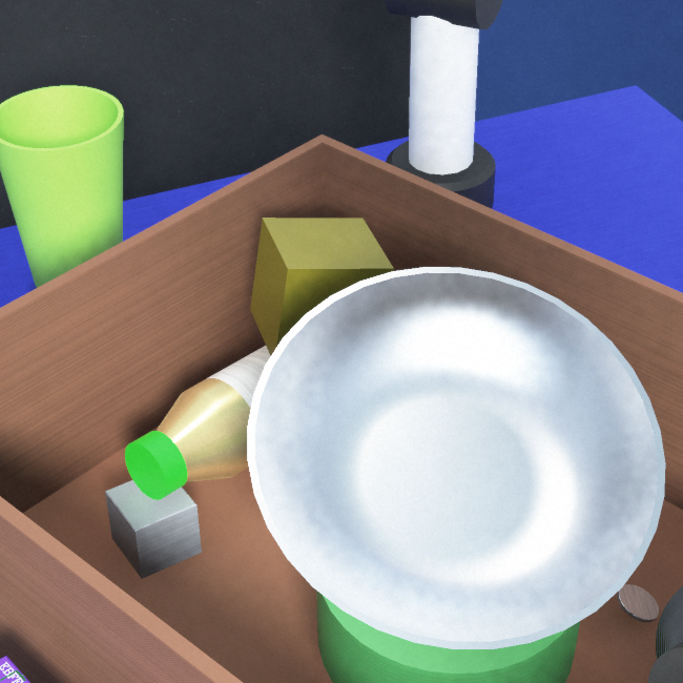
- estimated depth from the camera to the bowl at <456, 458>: 60.9 cm
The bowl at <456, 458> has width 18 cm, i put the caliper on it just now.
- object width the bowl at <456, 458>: 18 cm
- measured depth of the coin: 73.4 cm
